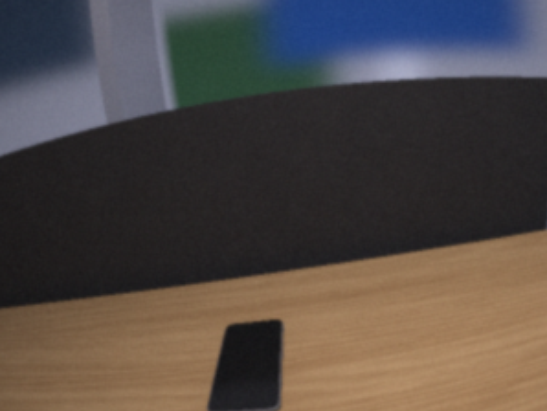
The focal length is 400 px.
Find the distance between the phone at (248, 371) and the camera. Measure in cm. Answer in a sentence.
I'd estimate 39.6cm.
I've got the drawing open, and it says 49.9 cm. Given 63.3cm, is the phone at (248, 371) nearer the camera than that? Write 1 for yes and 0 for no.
1
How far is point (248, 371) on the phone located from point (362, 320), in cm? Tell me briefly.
19.2cm
